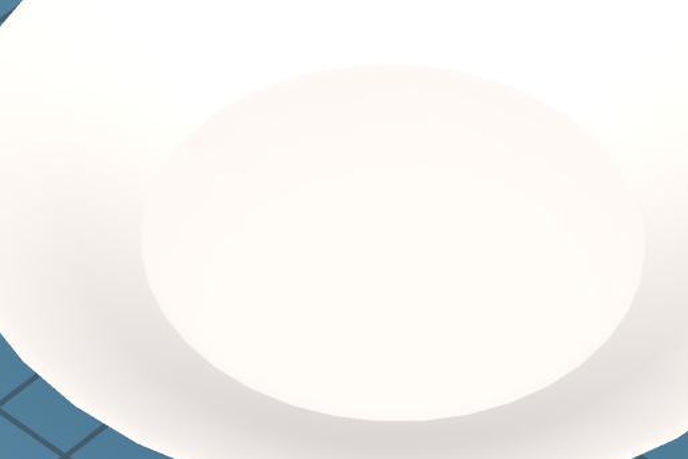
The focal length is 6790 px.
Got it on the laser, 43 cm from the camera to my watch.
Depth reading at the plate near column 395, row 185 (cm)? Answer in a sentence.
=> In camera coordinates, the plate near column 395, row 185 has a depth of 127 cm.
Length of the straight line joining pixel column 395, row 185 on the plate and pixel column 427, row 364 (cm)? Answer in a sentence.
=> A straight line from pixel column 395, row 185 on the plate to pixel column 427, row 364 would be 5 cm long.
